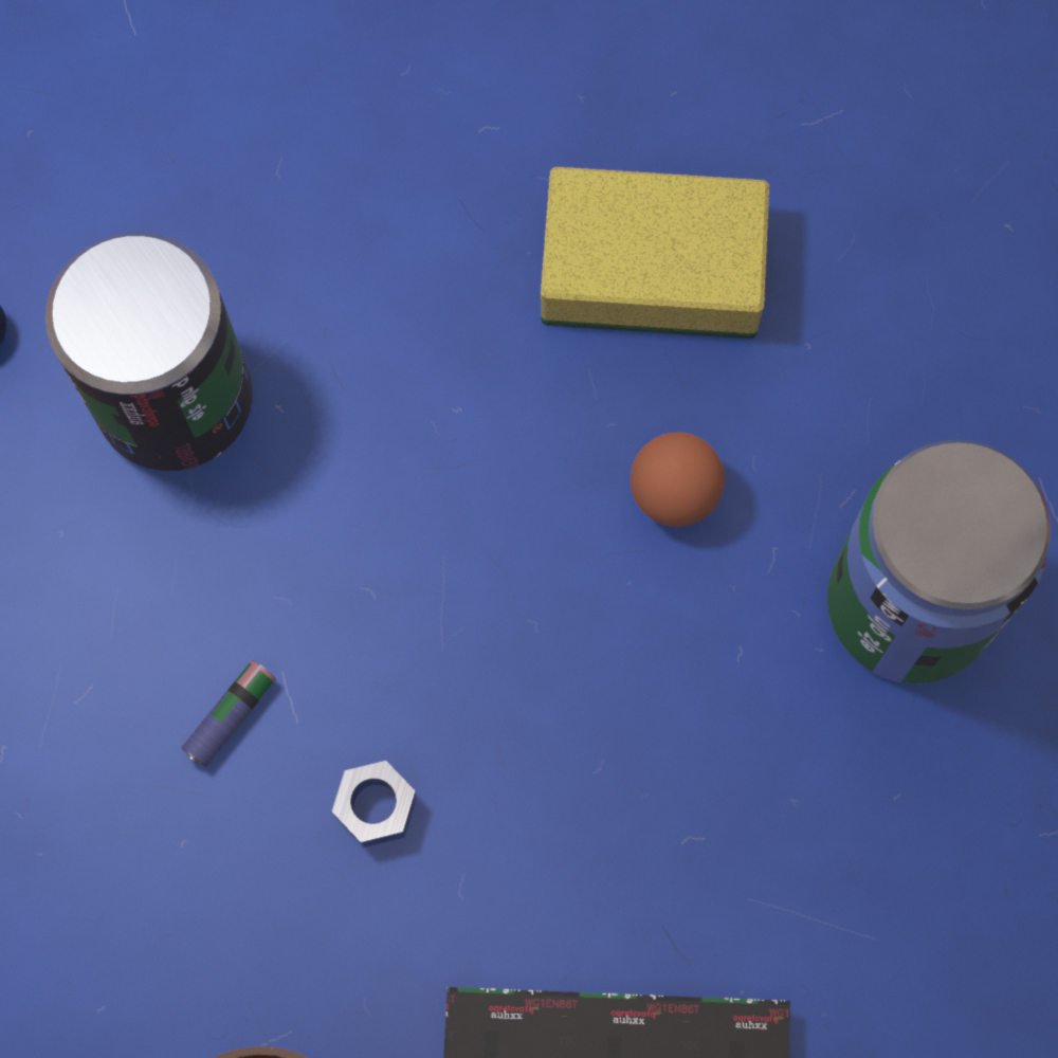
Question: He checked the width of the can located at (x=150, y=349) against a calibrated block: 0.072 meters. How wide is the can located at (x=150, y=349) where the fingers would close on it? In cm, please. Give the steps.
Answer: True span: about 7.2 cm (from the question)
So the width is 7.2 cm.
